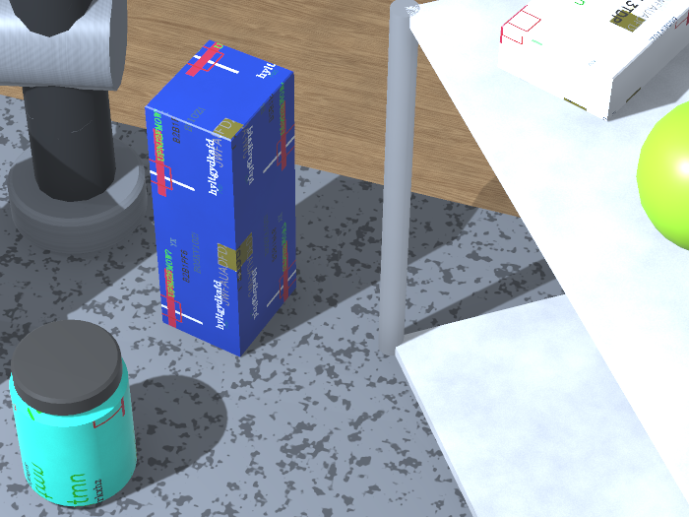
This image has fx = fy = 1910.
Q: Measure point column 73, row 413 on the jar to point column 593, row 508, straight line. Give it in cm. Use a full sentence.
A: Taking depth into account, point column 73, row 413 on the jar and point column 593, row 508 are 32.5 cm apart.
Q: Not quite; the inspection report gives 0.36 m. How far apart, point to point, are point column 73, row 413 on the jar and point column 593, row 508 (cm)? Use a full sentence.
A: Measured in 3D, the distance from point column 73, row 413 on the jar to point column 593, row 508 is 36 cm.
